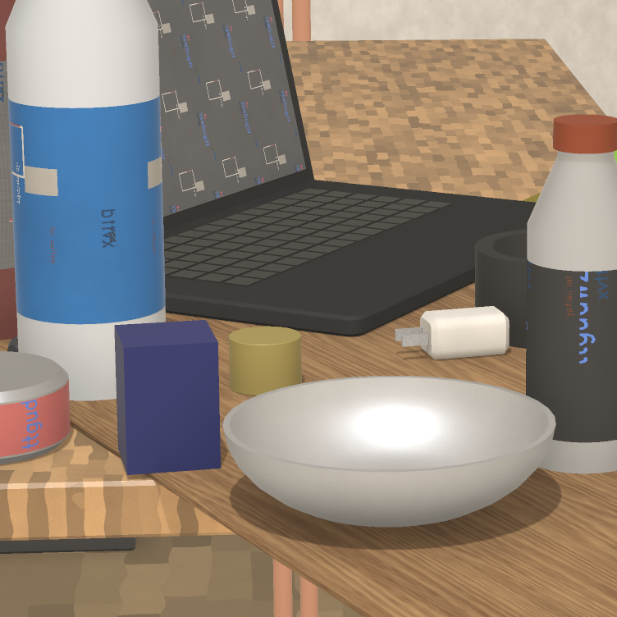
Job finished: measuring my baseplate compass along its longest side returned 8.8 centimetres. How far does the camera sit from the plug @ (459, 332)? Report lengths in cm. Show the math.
Physical size: about 6.2 cm
Endpoints: (394, 338), (509, 329)
Apparent size = sqrt((509 - 394)^2 + (338 - 329)^2) = 115 px
Focal length: about 2480 px
Distance from the camera = focal length * physical size / apparent size = 2480 * 6.2 / 115 = 133.7 cm
